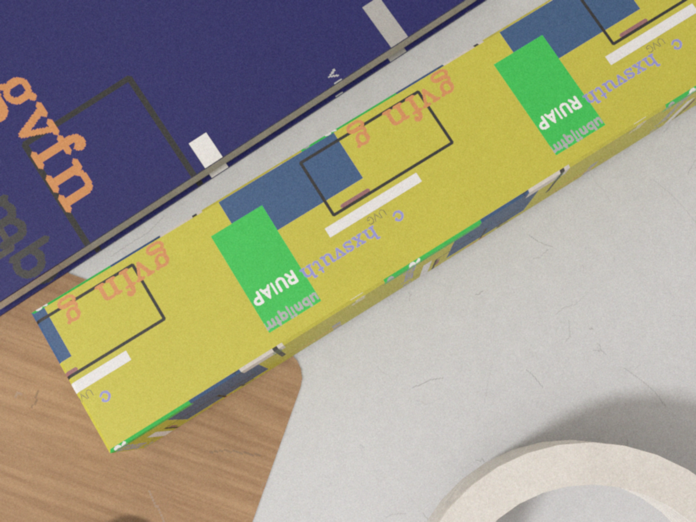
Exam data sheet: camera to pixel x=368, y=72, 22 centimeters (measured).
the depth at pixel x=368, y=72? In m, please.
0.22 metres.
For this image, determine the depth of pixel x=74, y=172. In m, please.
0.209 metres.
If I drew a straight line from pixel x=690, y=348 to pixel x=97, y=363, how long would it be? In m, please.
0.132 metres.
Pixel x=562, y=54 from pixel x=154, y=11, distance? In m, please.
0.096 metres.
